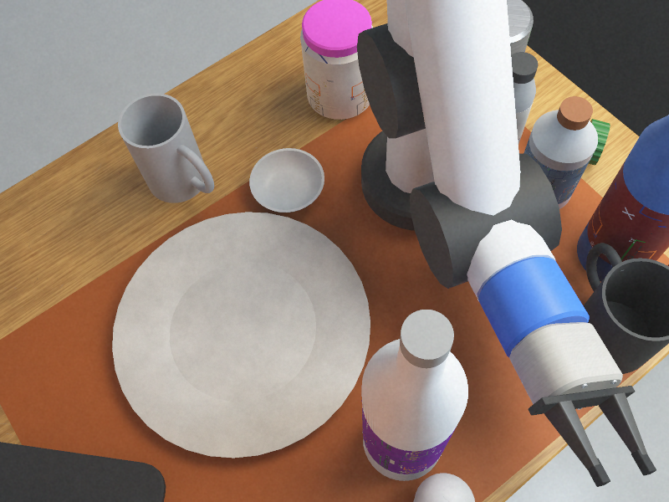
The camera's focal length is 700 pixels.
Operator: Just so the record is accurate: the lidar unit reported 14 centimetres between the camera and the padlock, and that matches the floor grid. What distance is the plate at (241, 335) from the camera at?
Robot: The distance between the lens and the plate at (241, 335) is 71.5 centimetres.
